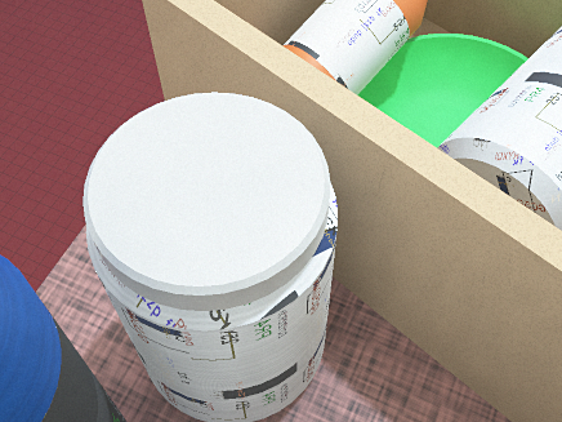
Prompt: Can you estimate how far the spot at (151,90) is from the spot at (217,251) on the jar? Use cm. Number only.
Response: 135.8

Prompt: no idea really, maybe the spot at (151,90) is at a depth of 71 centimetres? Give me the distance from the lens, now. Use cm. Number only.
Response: 150.8

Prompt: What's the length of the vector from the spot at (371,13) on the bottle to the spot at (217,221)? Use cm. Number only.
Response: 17.8

